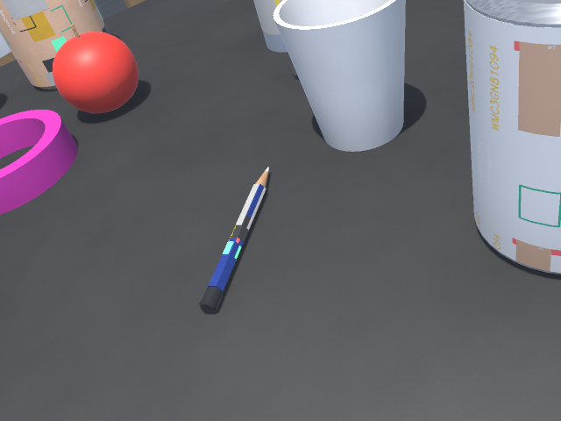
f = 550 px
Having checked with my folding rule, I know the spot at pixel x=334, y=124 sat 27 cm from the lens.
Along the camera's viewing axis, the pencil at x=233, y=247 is 23.7 cm out.
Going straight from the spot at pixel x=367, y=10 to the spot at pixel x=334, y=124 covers 6 cm.
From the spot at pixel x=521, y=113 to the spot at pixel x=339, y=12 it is 14.7 cm.
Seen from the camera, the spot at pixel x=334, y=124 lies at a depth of 27 cm.
